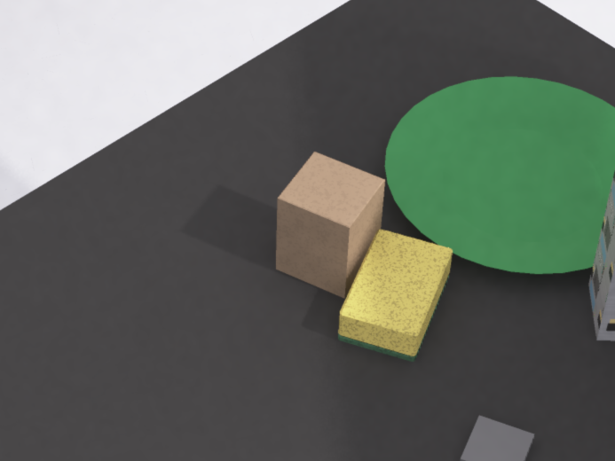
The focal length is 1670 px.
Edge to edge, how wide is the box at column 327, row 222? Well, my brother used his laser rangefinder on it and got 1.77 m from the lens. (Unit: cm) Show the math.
Depth ≈ 177.0 cm (your figure)
Opposite edges: (277, 201), (371, 241)
Size in the image = √((371 − 277)² + (241 − 201)²) = 102 px
True size = depth × size in the image / focal length = 177.0 × 102 / 1670 = 10.8 cm
